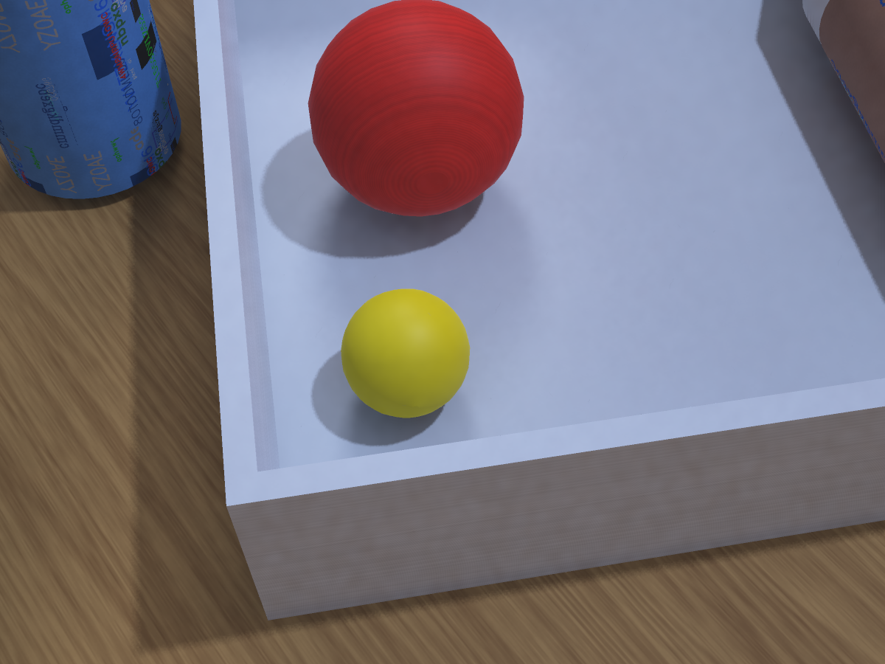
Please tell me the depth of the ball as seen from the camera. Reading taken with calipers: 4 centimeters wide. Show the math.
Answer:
True size = 4.0 cm (as stated)
Endpoints: (360, 398), (451, 307)
Apparent size = √((451 − 360)² + (398 − 307)²) = 129 px
Focal length ≈ 1100 px
Distance = focal length × true size ÷ apparent size = 1100 × 4.0 ÷ 129 = 34.1 cm
